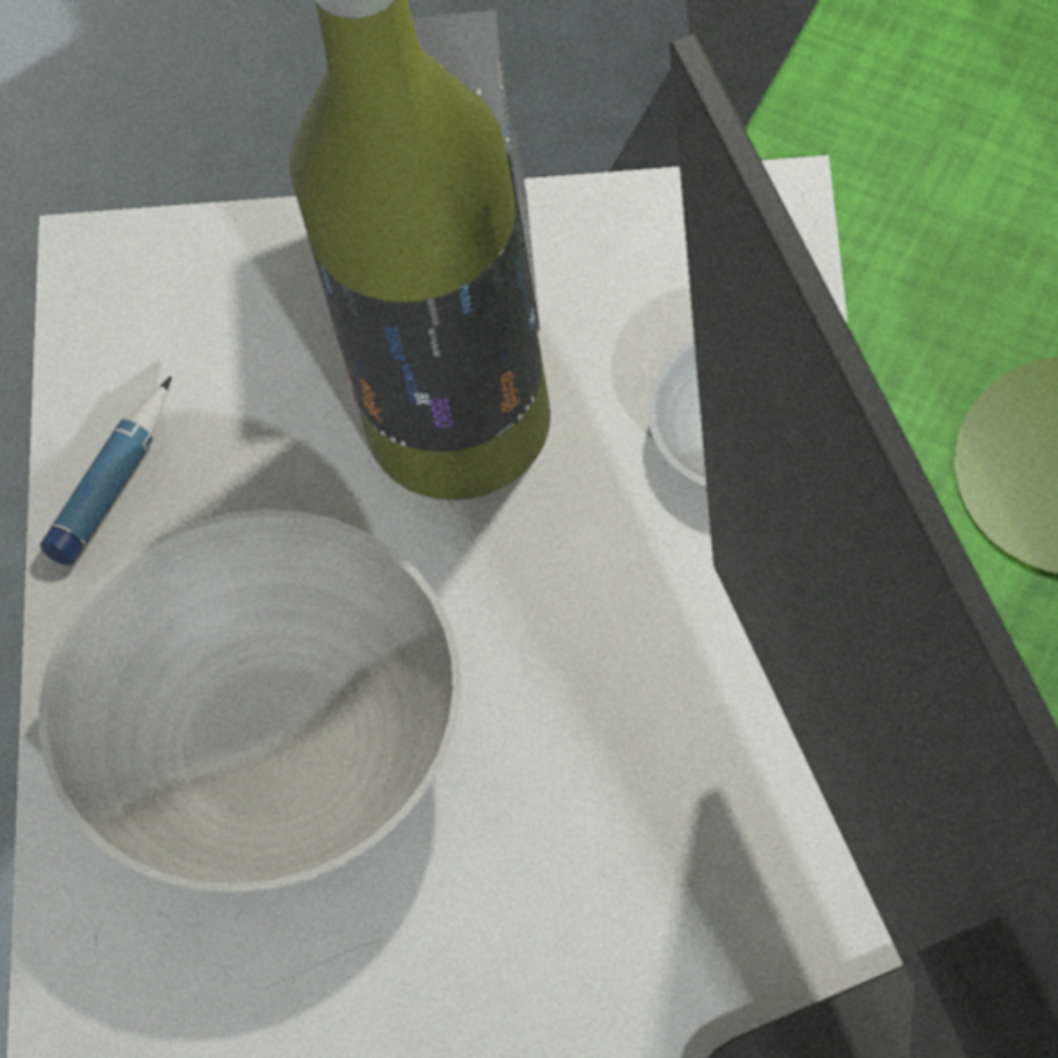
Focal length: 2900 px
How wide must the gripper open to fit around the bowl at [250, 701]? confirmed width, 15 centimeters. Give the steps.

Physical size = 15.0 cm (as stated)
Answer: 15.0 cm
